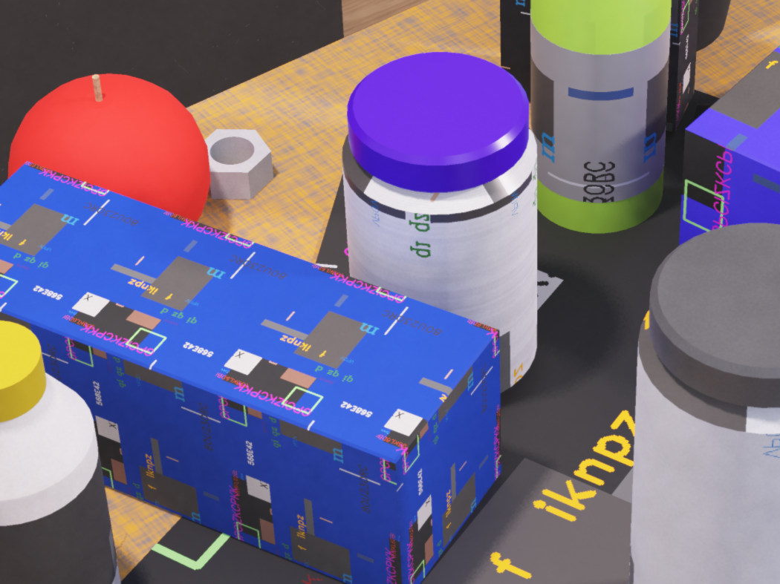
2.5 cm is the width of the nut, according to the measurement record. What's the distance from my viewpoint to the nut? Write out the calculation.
Physical size = 2.5 cm, as given
Opposite edges: (209, 165), (271, 162)
Apparent size = √((271 - 209)² + (165 - 162)²) = 62 px
Focal length ≈ 2500 px
Depth = focal length · physical size / apparent size = 2500 · 2.5 / 62 = 100.8 cm
